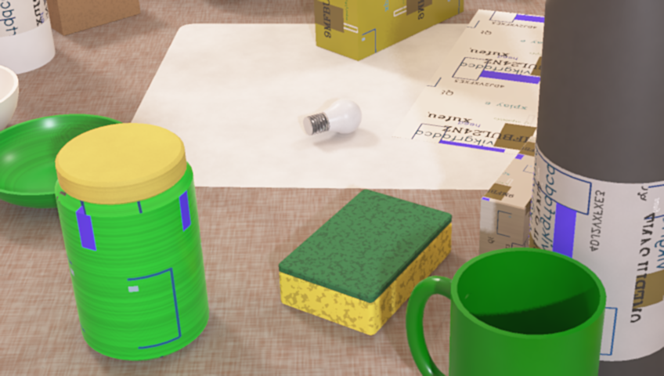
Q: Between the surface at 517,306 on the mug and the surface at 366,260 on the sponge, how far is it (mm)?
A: 146mm
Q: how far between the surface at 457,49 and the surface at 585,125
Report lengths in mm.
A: 543mm
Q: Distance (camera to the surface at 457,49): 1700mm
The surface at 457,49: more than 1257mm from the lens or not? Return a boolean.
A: True
